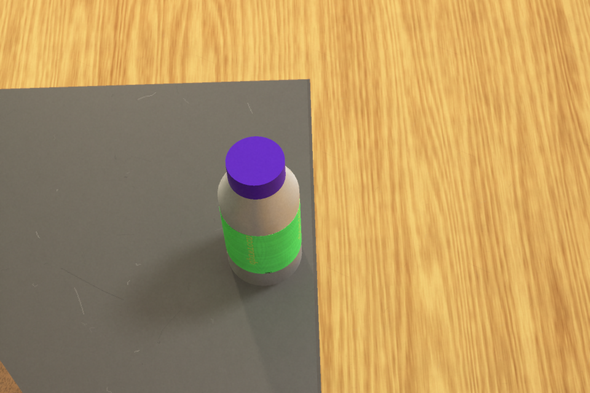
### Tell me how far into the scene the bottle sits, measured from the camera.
51 centimetres

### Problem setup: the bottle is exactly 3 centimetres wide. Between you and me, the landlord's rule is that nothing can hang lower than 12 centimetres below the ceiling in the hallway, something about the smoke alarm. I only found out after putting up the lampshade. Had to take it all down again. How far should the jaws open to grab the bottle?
3 centimetres

